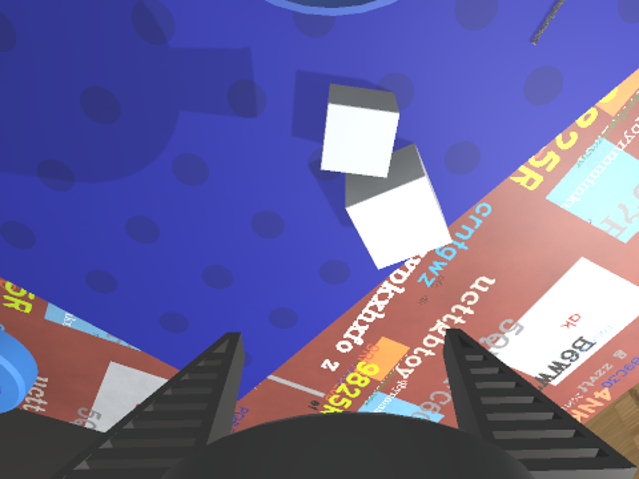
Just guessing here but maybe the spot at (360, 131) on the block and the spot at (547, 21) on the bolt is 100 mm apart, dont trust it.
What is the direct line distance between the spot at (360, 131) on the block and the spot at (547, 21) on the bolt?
approximately 110 mm

